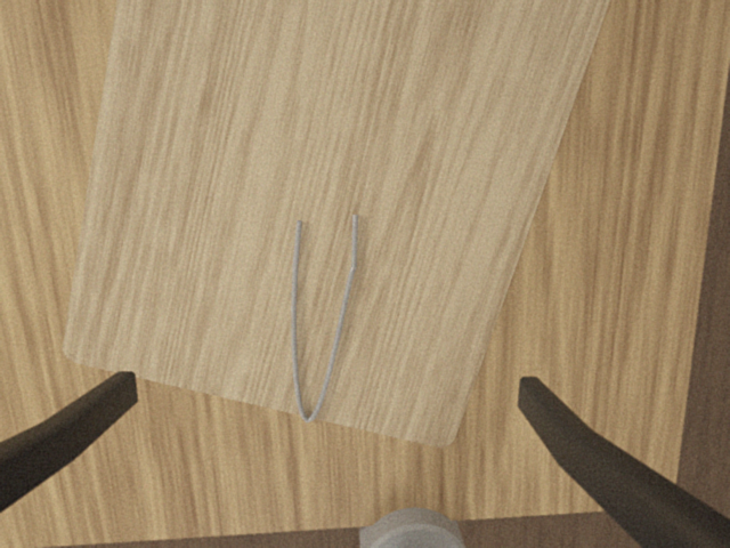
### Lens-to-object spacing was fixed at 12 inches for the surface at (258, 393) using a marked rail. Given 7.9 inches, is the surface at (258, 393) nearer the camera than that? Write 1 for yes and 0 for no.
0

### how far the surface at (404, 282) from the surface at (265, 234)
3.9 inches

